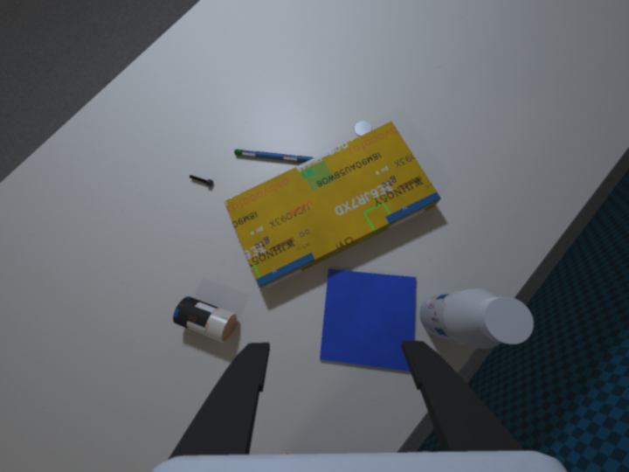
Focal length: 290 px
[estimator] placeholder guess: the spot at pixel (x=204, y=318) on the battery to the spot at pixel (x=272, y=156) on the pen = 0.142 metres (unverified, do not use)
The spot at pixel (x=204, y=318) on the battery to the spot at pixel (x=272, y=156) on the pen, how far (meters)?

0.216 metres

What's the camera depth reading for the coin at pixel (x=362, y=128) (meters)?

0.389 metres

